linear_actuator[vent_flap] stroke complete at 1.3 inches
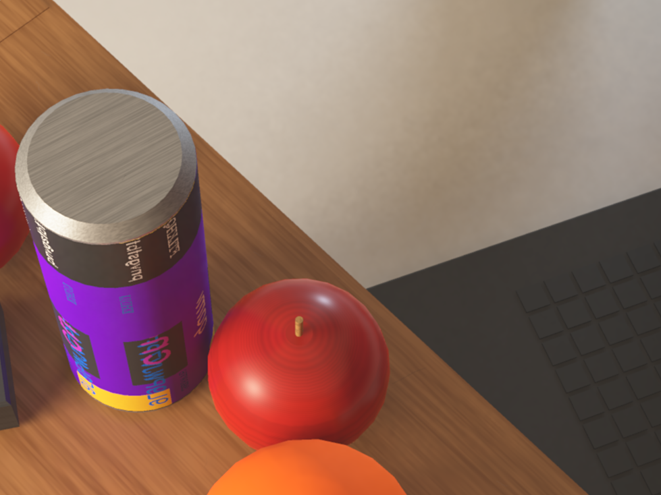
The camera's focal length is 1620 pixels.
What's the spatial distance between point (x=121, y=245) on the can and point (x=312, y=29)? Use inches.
25.7 inches

